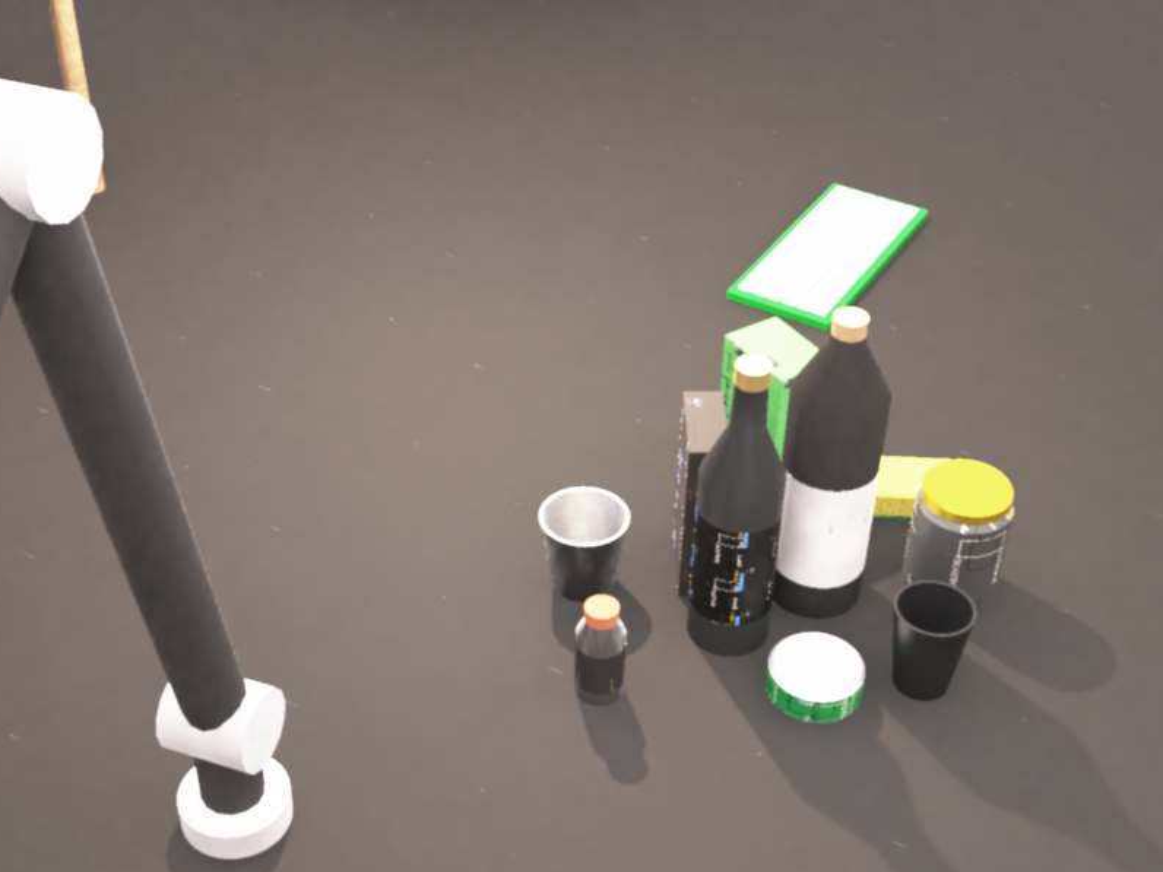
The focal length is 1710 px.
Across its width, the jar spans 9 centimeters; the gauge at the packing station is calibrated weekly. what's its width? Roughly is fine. 9 centimeters
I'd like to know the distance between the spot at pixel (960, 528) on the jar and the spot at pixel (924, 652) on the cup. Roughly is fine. 14 centimeters
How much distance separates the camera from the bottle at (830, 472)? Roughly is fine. 157 centimeters
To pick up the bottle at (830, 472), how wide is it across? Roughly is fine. 9 centimeters
